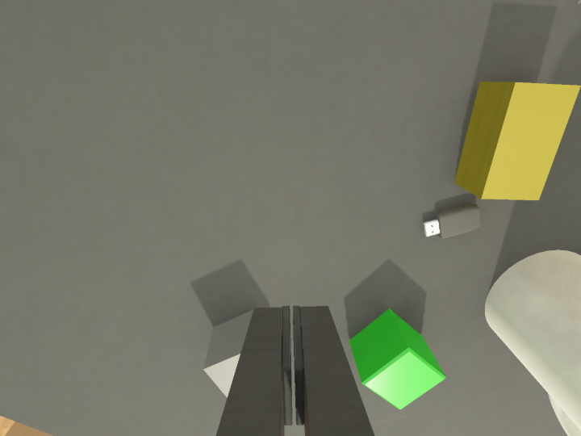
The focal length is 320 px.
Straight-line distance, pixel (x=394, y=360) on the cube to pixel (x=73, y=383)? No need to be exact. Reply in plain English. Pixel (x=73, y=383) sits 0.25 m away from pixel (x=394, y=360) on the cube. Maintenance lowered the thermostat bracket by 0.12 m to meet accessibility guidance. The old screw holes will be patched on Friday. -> Straight line: 0.25 m.
